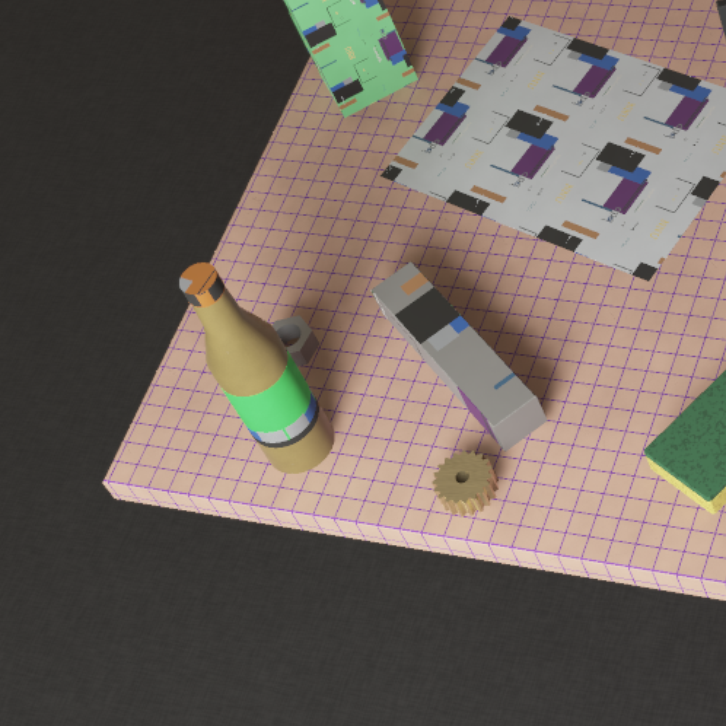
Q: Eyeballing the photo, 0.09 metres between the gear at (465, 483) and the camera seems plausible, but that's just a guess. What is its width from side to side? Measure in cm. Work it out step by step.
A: Distance ≈ 178.9 cm
Opposite edges: (437, 497), (494, 469)
Span in the image = √((494 − 437)² + (497 − 469)²) = 64 px
Focal length ≈ 2250 px
Real span = distance × span in the image ÷ focal length = 178.9 × 64 ÷ 2250 = 5.1 cm
